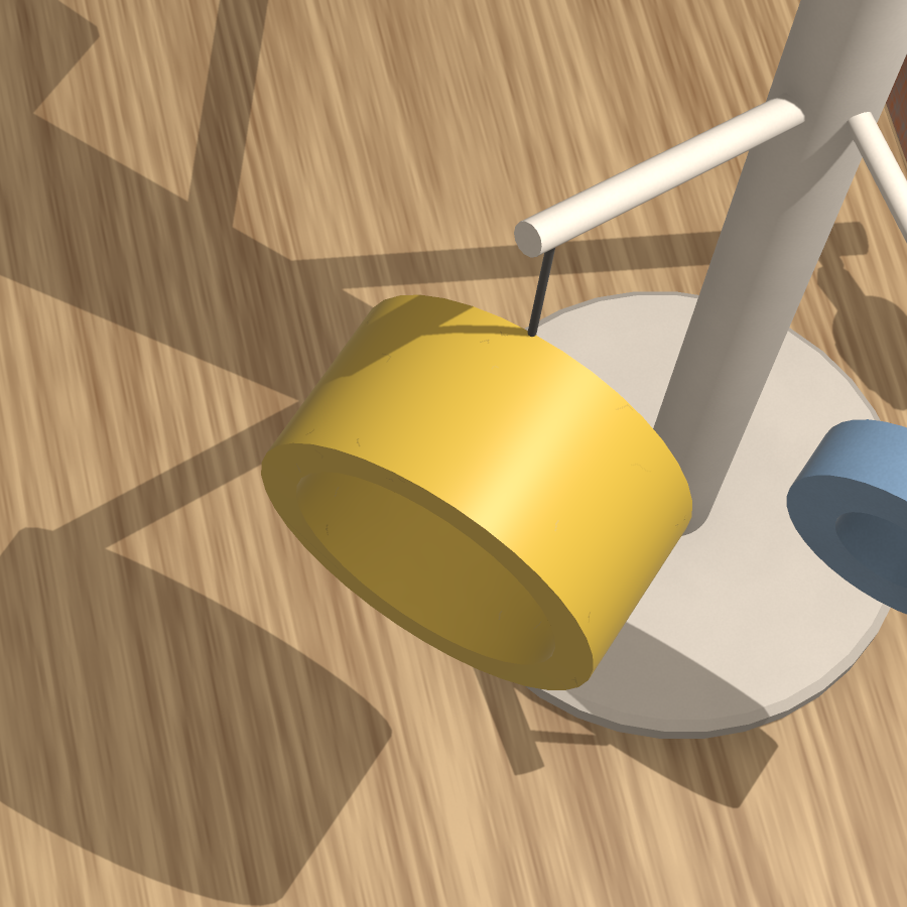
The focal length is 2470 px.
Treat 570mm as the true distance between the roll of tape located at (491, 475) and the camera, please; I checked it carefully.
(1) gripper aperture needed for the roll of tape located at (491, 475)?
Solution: around 94mm
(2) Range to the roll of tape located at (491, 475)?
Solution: 570mm
